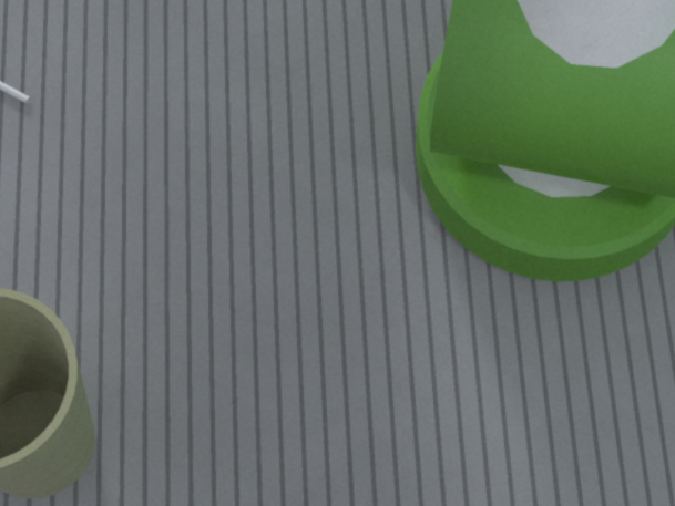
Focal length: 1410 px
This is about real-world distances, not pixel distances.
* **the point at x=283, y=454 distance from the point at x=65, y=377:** 95 millimetres
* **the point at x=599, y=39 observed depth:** 496 millimetres
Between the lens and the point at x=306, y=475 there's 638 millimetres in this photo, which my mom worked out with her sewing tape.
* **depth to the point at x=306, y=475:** 638 millimetres
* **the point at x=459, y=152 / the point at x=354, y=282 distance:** 101 millimetres
